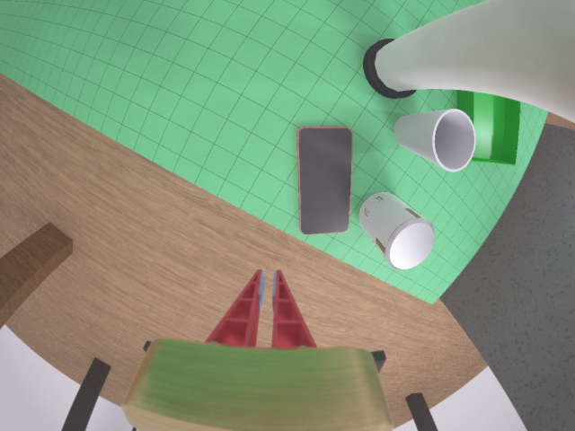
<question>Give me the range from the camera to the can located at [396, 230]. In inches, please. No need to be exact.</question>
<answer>around 10 inches</answer>
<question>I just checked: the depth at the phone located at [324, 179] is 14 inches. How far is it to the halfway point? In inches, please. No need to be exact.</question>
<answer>7 inches</answer>
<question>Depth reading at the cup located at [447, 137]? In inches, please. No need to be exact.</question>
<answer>around 11 inches</answer>
